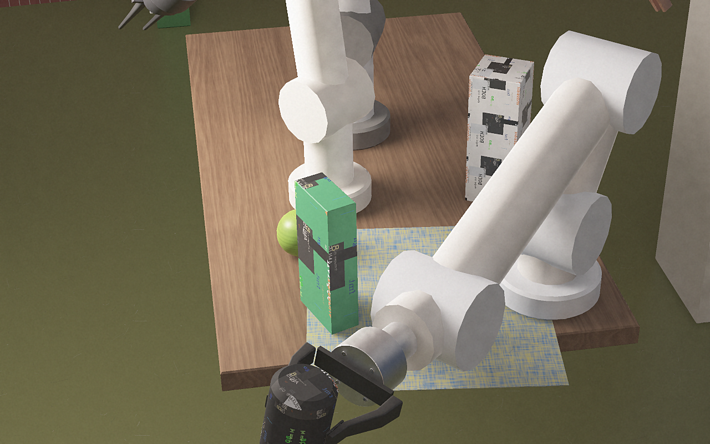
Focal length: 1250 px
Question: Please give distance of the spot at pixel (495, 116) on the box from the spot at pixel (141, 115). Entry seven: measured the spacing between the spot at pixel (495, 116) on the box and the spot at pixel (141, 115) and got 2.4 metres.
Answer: 2.4 metres

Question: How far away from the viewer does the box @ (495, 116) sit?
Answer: ~1.7 metres

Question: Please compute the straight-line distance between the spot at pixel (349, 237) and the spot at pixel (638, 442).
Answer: ~1.4 metres

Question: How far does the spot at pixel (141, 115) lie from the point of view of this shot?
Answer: ~3.9 metres

